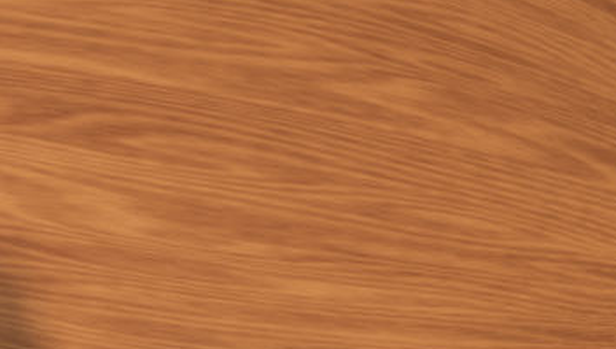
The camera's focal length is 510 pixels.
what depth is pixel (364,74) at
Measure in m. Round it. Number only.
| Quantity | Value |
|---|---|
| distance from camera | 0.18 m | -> 0.18
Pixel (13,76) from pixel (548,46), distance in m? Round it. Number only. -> 0.21
